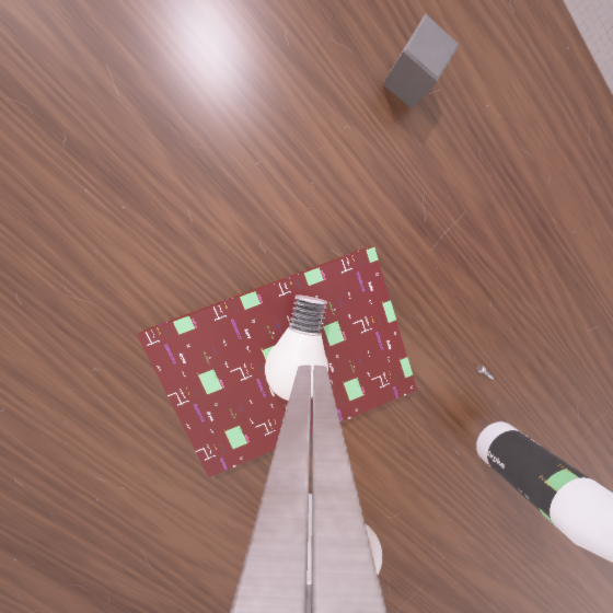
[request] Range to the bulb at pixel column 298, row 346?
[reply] 0.19 m.
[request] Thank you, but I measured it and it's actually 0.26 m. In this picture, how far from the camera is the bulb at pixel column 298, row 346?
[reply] 0.26 m from the camera.
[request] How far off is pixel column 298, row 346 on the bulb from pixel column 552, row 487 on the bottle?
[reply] It comes to 0.33 m.
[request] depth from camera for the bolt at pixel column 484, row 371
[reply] 0.37 m.
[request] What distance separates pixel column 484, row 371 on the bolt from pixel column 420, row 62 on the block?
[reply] 0.37 m
